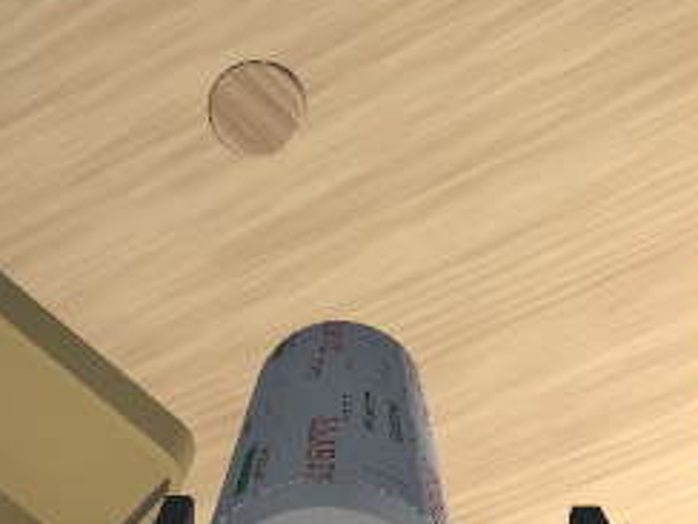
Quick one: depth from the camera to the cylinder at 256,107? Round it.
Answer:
24 centimetres
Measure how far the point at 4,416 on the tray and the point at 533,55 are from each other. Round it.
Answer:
24 centimetres
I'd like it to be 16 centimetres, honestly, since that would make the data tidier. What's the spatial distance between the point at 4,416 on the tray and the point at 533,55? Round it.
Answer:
24 centimetres
